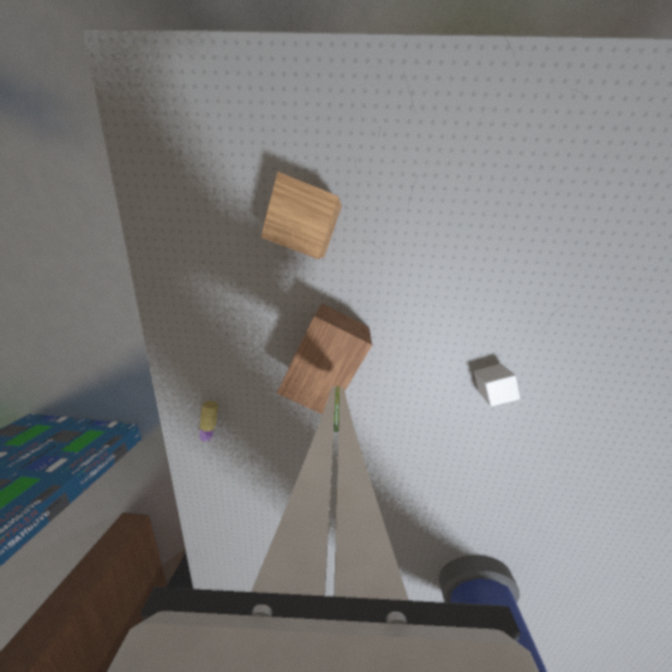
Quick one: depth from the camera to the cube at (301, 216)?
171 mm.
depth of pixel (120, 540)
1359 mm.
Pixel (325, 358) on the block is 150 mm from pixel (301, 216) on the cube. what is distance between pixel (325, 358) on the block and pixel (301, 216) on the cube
150 mm.
